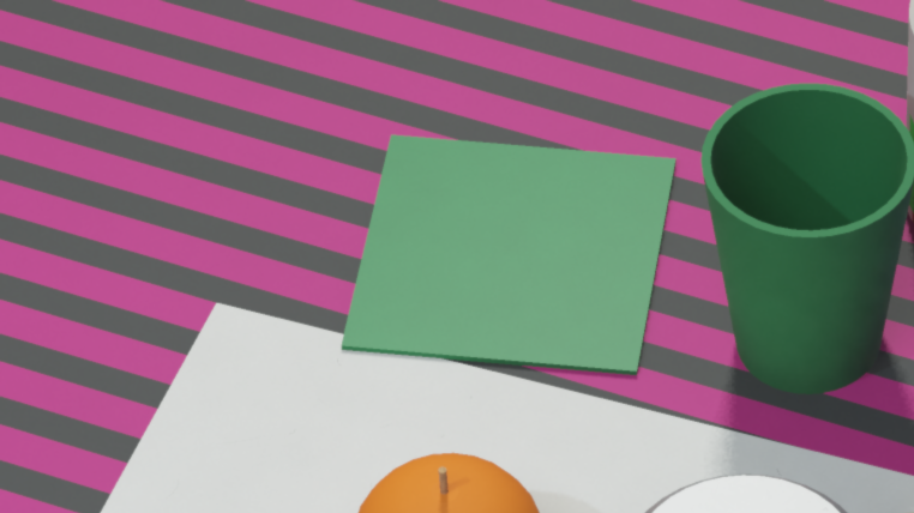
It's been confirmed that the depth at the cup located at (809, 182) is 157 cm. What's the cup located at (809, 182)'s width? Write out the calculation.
Distance from the camera ≈ 157.0 cm, as given
Endpoints: (718, 255), (904, 219)
Span in pixels = √((904 − 718)² + (255 − 219)²) = 189 px
Focal length ≈ 4970 px
Physical span = distance from the camera × span in pixels / focal length = 157.0 × 189 / 4970 = 6.0 cm
